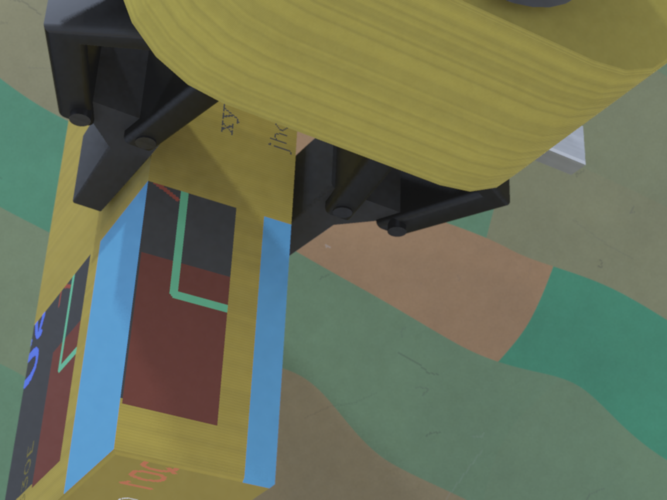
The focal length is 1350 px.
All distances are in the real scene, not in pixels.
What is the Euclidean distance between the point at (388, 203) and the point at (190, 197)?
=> about 4.7 centimetres
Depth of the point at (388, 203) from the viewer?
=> about 31.5 centimetres
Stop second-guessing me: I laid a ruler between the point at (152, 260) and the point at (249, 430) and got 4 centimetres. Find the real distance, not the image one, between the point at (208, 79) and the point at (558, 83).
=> about 6.1 centimetres
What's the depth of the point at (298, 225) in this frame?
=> about 30.9 centimetres
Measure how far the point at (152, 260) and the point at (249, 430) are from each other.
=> 4 centimetres
